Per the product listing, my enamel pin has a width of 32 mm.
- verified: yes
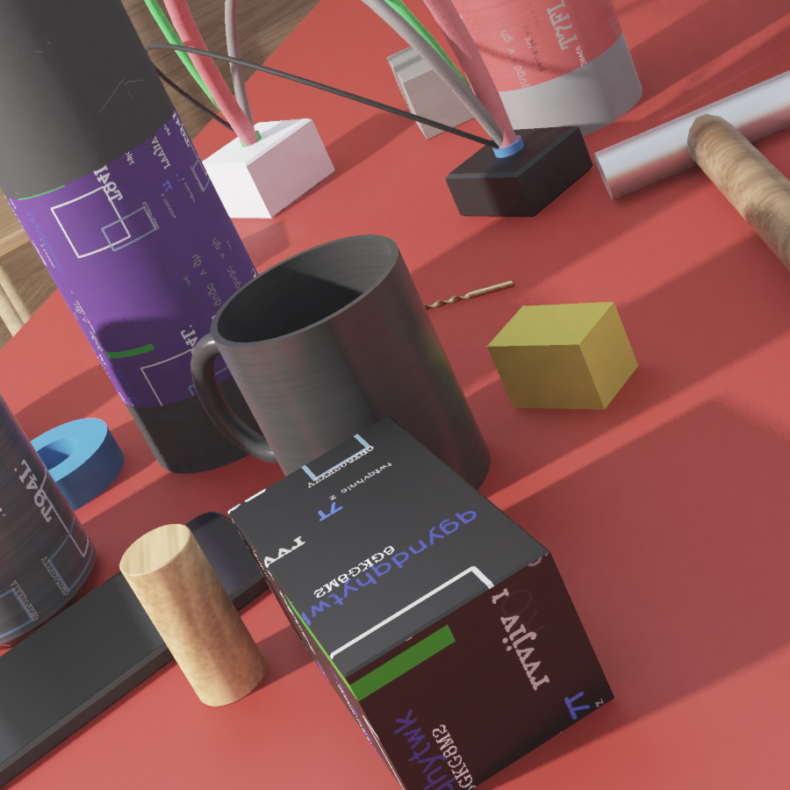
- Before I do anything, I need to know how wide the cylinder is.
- 27 mm
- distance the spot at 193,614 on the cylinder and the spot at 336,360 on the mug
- 105 mm
